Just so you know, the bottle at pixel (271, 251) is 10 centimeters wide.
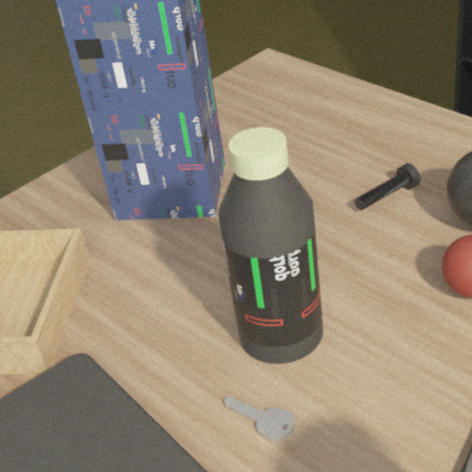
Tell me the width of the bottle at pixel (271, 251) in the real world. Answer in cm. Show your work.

Physical size = 10.0 cm, as given
No estimate is needed, so the answer is 10.0 cm.
